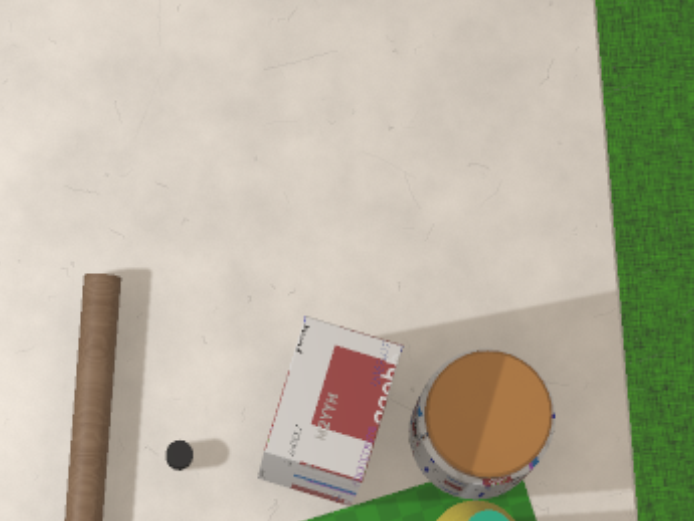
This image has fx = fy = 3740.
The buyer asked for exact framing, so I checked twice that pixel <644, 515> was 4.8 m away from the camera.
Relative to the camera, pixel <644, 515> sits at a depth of 4.8 m.
